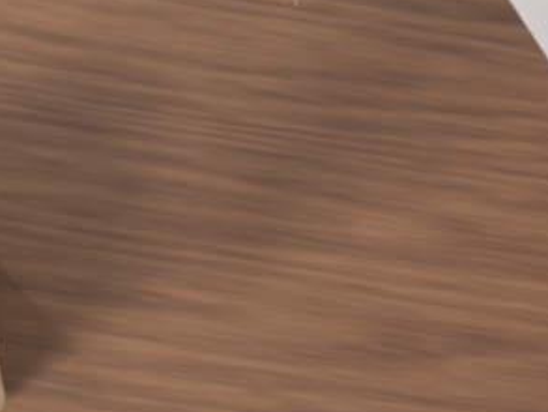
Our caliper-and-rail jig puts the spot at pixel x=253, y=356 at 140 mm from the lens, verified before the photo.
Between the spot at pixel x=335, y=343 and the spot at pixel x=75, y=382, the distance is 40 mm.
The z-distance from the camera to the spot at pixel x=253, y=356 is 140 mm.
